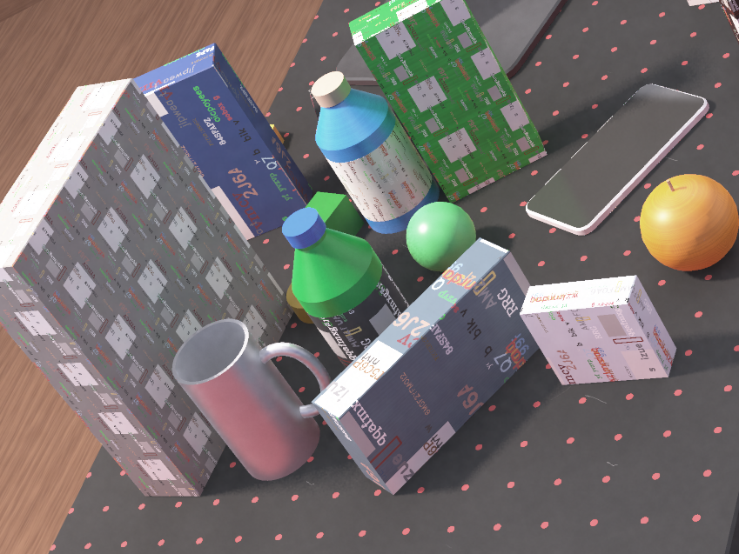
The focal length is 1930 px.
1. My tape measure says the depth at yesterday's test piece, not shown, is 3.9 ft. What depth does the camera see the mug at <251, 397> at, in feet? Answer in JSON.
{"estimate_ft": 4.7}
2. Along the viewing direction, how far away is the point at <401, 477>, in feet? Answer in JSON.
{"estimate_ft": 4.6}
